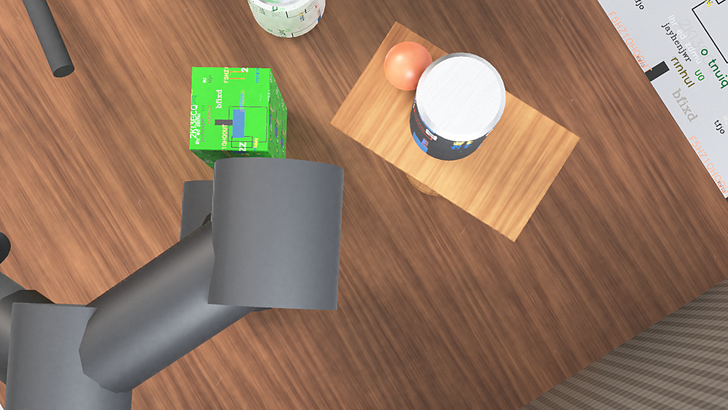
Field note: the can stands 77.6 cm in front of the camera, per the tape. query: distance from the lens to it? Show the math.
Distance from the camera ~ 77.6 cm (from the question)
No estimate is needed, so the answer is 77.6 cm.
